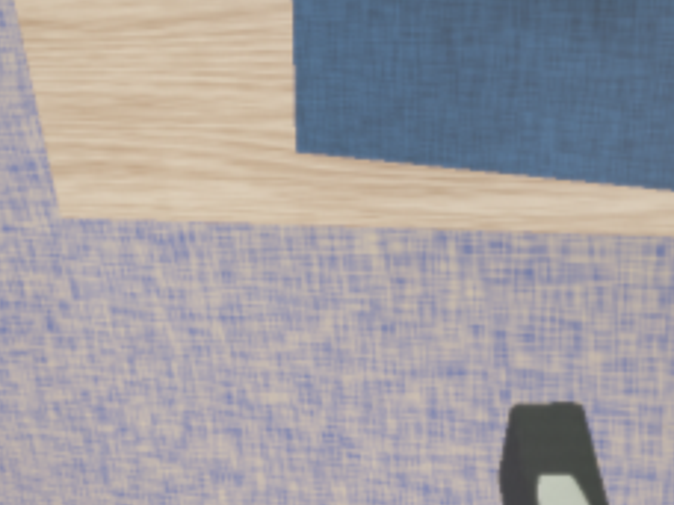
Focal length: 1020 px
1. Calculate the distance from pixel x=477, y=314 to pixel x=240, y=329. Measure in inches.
12.2 inches.
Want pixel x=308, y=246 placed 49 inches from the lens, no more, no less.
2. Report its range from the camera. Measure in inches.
48.1 inches.
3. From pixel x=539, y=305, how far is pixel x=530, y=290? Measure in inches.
0.8 inches.
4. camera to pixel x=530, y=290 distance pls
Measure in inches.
45.6 inches.
